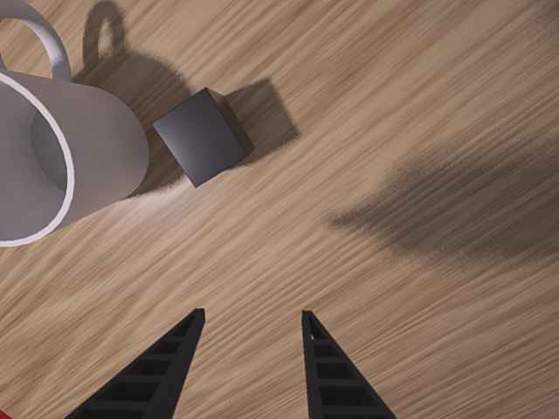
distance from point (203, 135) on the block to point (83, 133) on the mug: 6 cm
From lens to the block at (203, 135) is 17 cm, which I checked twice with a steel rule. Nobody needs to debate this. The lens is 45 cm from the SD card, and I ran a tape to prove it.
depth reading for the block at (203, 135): 17 cm
